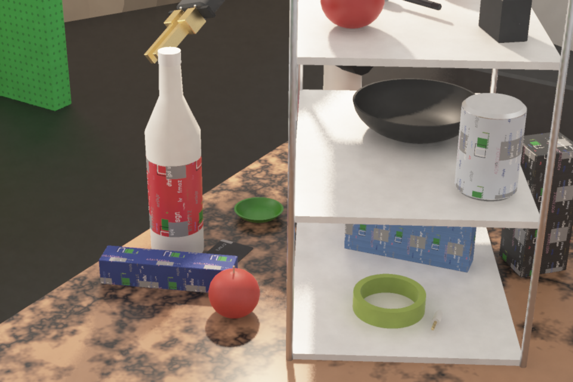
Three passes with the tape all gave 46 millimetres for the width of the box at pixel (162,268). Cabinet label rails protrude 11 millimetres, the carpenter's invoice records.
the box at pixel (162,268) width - 46 millimetres.
